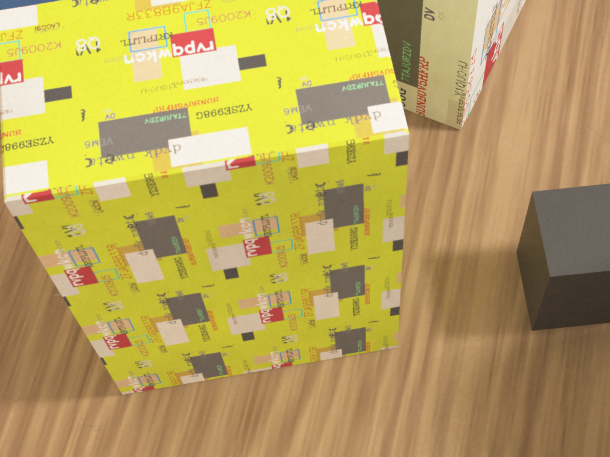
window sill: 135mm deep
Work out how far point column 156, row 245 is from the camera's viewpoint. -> 307mm
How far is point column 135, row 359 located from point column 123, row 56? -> 123mm
